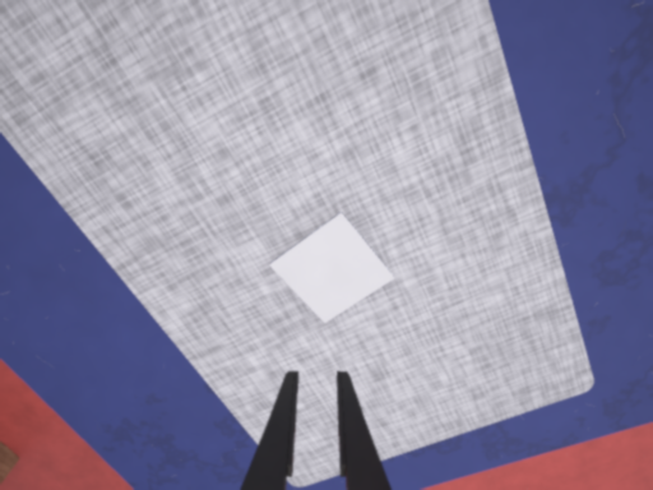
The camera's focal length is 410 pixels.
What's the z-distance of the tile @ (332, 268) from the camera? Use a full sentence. The camera sees the tile @ (332, 268) at a depth of 10 inches.
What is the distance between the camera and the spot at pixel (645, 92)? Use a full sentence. The range from the camera to the spot at pixel (645, 92) is 8.4 inches.
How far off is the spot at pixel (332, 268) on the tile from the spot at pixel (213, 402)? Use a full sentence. In the real scene, the spot at pixel (332, 268) on the tile and the spot at pixel (213, 402) are separated by 5.7 inches, point to point.
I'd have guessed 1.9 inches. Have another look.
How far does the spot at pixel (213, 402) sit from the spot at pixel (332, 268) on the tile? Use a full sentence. Between the spot at pixel (332, 268) on the tile and the spot at pixel (213, 402), the distance is 5.7 inches.
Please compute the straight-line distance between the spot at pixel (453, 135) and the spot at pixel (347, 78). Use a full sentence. Measured point to point, the spot at pixel (453, 135) and the spot at pixel (347, 78) are 2.5 inches apart.
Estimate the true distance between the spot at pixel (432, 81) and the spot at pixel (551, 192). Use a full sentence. From the spot at pixel (432, 81) to the spot at pixel (551, 192) it is 3.8 inches.
